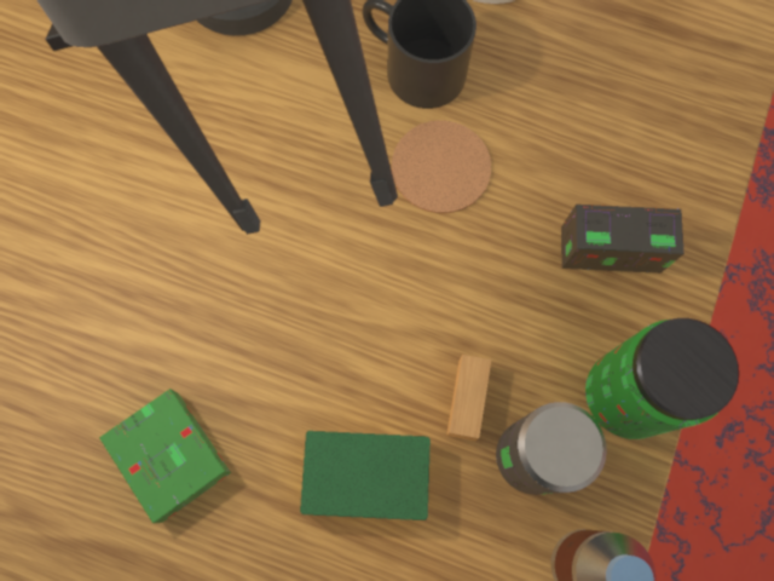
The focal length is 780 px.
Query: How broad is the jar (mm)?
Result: 81 millimeters
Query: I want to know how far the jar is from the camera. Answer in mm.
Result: 568 millimeters
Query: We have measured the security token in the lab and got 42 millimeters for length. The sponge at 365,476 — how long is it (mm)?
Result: 105 millimeters
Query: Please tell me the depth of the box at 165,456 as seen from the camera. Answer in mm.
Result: 659 millimeters
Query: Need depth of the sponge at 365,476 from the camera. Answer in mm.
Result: 649 millimeters
